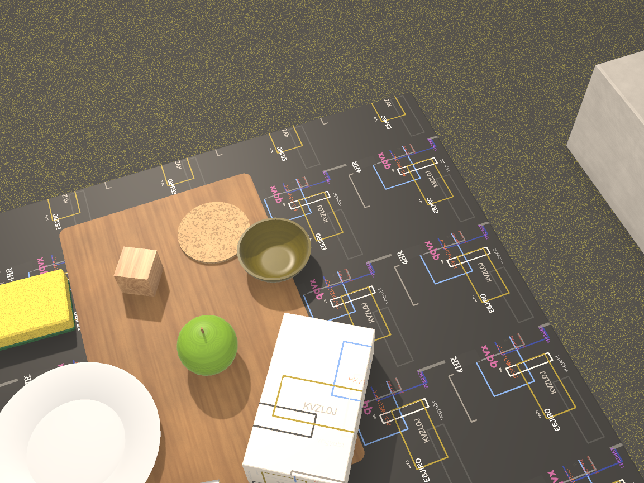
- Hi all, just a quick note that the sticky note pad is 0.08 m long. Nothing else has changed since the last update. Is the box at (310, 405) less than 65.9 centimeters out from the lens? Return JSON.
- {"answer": false}
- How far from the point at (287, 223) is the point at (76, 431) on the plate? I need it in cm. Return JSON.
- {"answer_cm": 34}
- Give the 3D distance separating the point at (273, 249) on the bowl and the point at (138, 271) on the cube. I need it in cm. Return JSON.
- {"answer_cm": 16.6}
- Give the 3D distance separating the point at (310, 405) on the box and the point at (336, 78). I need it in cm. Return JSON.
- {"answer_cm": 132.2}
